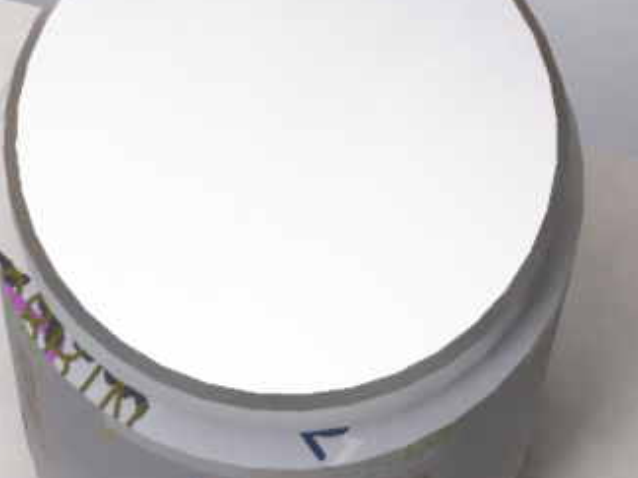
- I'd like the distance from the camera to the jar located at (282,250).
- 57.8 cm
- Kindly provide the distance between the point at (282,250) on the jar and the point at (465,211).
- 2.6 cm
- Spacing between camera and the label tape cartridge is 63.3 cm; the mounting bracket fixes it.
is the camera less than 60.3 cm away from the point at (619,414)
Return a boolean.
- false
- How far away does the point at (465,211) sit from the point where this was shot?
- 58 cm
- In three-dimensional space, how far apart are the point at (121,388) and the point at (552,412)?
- 14 cm
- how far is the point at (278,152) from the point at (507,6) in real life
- 3.9 cm
